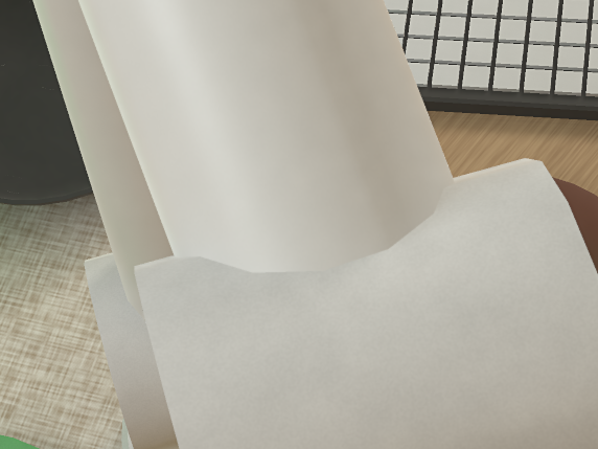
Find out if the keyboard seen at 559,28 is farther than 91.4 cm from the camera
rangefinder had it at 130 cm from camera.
Yes
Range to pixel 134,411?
~100.7 cm
